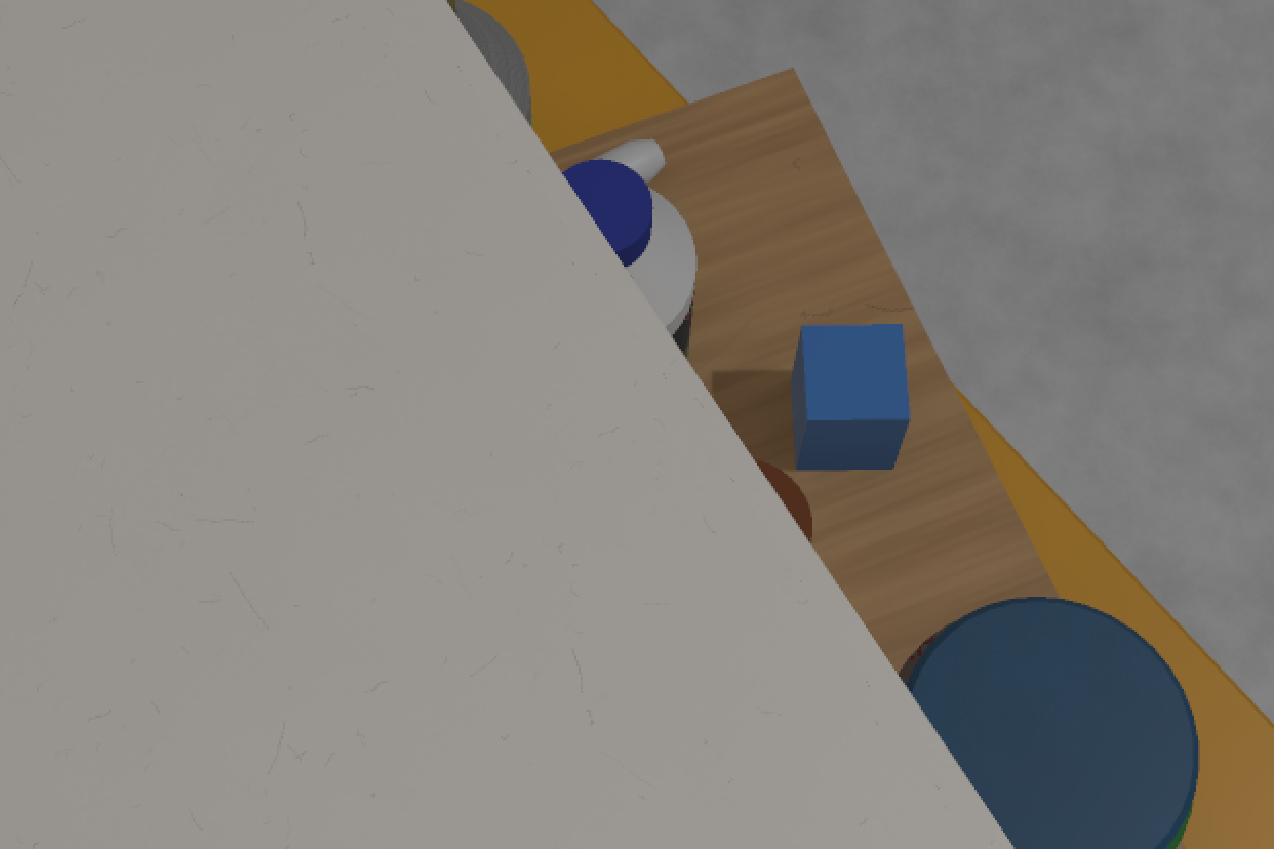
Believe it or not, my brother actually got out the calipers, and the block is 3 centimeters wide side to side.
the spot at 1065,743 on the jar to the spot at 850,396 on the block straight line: 13 centimeters
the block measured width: 3 centimeters
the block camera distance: 60 centimeters
